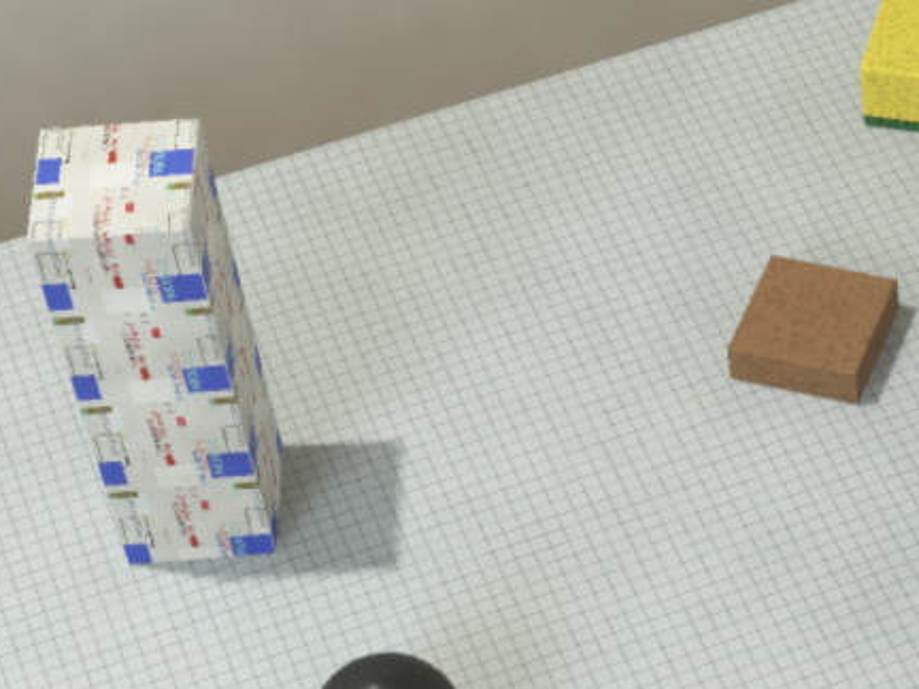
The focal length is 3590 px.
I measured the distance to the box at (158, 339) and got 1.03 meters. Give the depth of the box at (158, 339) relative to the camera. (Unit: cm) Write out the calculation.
Depth ≈ 103.0 cm, as given
There's nothing to calculate: the depth is 103.0 cm.
